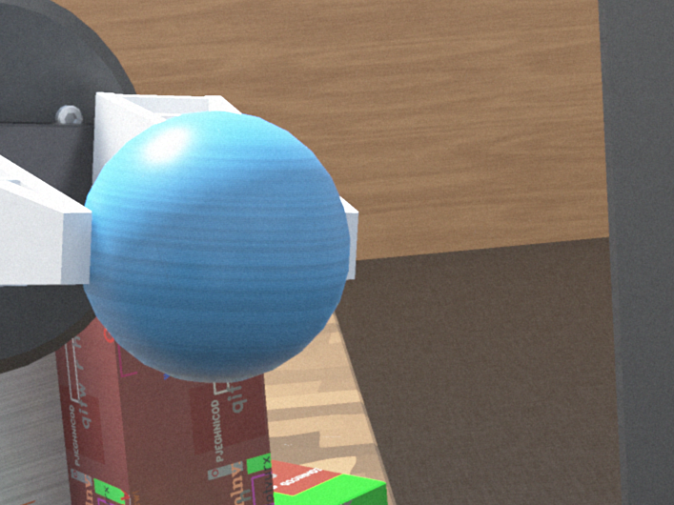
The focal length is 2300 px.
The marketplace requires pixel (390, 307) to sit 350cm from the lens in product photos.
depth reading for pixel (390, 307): 406.4cm
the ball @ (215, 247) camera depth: 31.7cm
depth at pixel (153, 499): 84.5cm
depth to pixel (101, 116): 41.9cm
